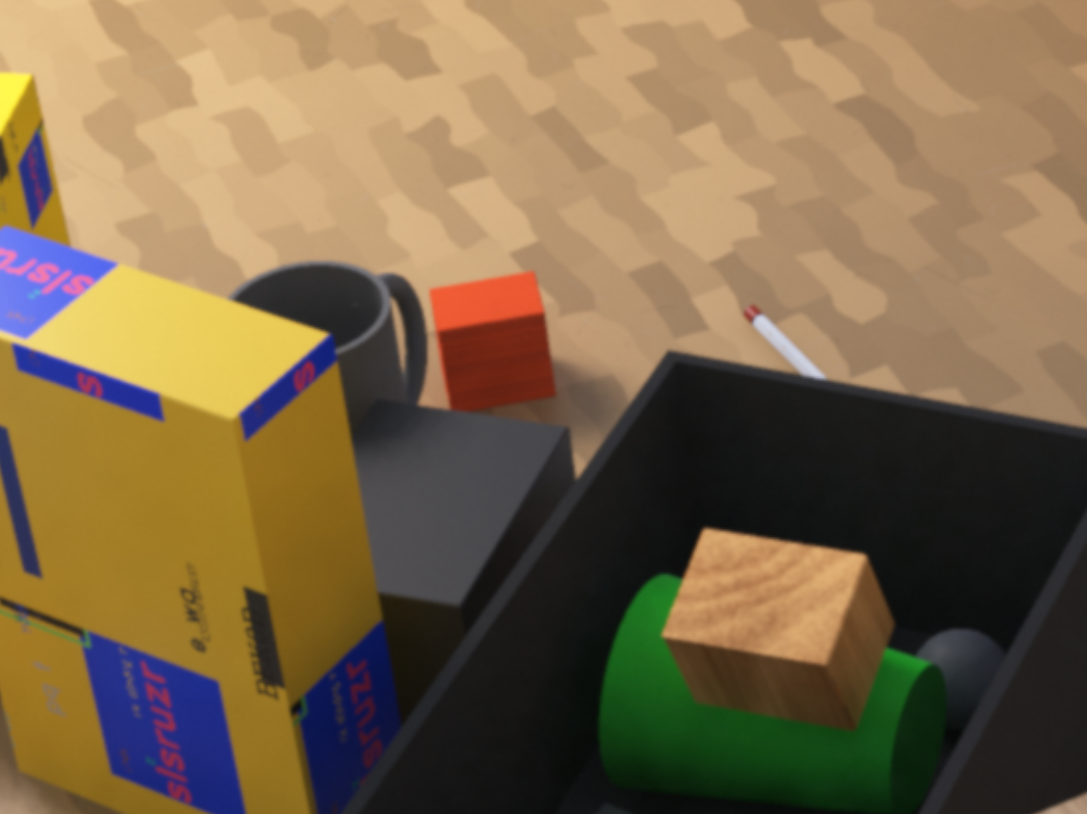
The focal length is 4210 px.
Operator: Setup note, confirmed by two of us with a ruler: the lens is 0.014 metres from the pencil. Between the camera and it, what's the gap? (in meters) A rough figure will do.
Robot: That 0.014 metres doesn't fit this picture. I'd estimate 1.9 metres.
